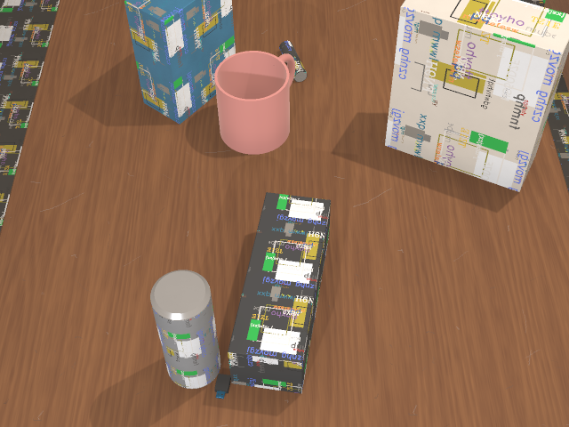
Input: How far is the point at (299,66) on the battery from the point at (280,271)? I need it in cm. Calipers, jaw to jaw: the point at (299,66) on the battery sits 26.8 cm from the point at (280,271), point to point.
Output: 26.8 cm.
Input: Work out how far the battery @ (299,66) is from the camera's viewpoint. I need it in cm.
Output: 81.9 cm.
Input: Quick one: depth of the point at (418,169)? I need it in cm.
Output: 75 cm.
